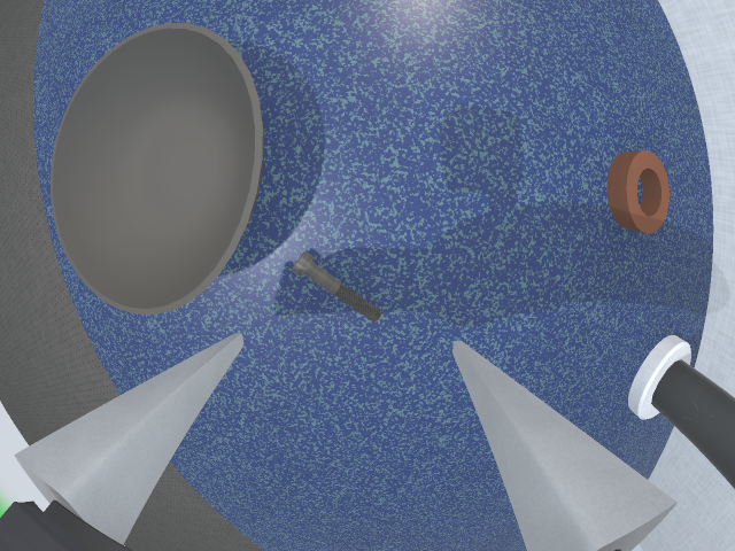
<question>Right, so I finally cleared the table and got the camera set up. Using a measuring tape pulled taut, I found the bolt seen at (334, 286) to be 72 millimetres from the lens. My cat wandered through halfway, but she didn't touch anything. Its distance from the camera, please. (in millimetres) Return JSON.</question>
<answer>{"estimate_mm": 72}</answer>
